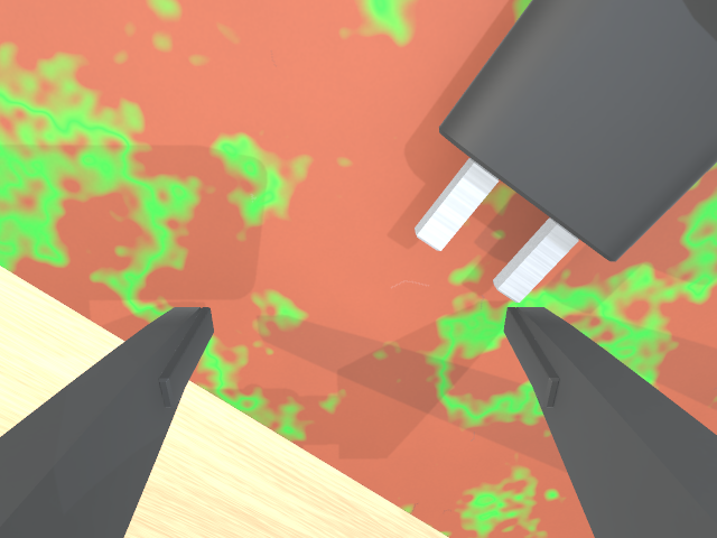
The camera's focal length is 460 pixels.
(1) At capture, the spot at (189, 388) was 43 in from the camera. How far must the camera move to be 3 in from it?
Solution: 40 in
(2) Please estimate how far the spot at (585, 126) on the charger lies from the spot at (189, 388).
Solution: 45.3 in
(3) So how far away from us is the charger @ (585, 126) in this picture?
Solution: 2.9 in
